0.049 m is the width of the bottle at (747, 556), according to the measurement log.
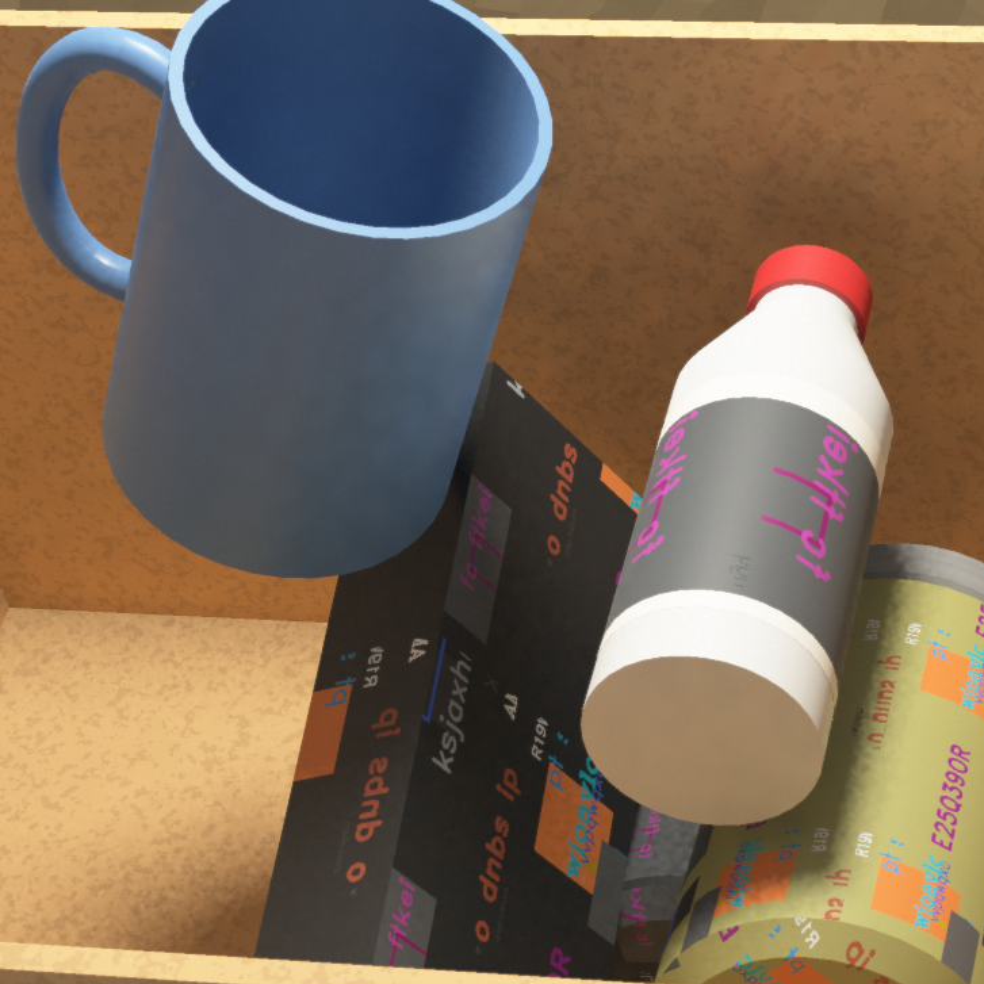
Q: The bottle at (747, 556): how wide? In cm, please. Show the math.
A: Real size: about 4.9 cm (as stated)
No estimate is needed, so the answer is 4.9 cm.
